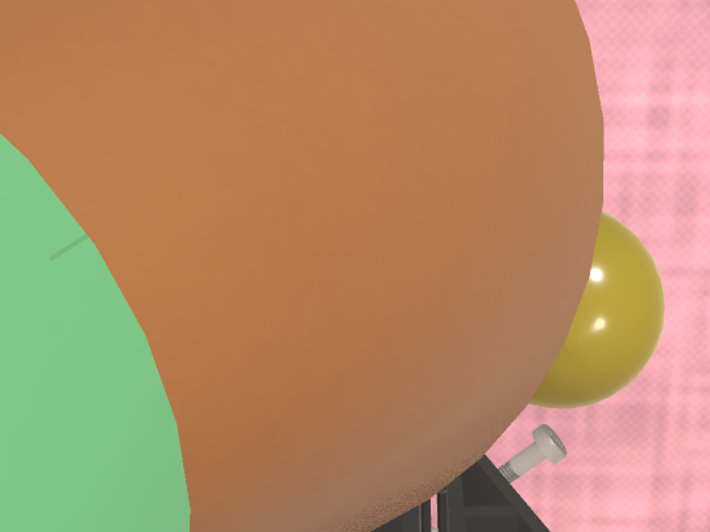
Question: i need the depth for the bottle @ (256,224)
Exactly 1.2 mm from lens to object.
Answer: Roughly 32 mm. The 1.2 mm figure must have the wrong number or unit.

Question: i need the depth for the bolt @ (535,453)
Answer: about 198 mm

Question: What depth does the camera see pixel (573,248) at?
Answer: about 58 mm

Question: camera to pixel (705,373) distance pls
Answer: about 195 mm

